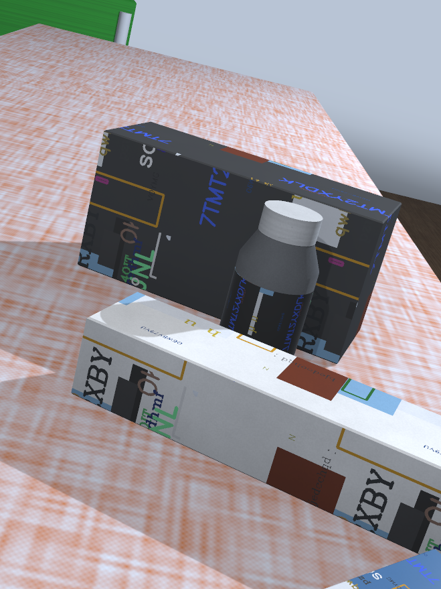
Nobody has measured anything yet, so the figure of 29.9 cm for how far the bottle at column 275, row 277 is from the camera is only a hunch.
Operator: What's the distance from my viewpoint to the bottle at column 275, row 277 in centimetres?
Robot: around 41.4 cm
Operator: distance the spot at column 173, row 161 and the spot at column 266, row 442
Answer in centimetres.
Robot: around 20.1 cm
